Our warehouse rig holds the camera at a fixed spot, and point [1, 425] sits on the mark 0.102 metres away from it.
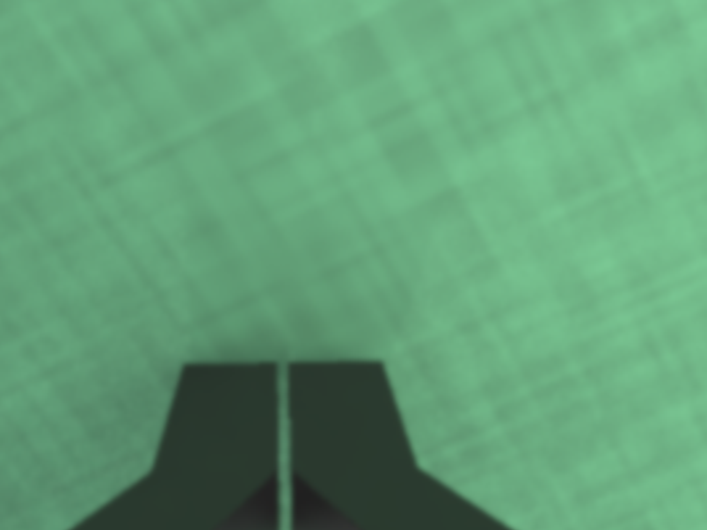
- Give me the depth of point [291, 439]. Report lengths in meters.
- roughly 0.09 metres
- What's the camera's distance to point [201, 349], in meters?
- roughly 0.1 metres
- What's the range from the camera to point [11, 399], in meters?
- roughly 0.101 metres
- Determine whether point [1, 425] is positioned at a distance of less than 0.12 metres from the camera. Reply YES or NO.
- YES
